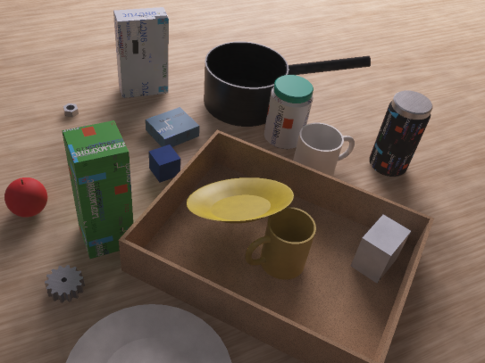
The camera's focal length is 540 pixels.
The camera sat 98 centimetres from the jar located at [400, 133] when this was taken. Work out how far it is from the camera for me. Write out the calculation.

Depth: about 98.0 cm (given)
There's nothing to calculate: the depth is 98.0 cm.
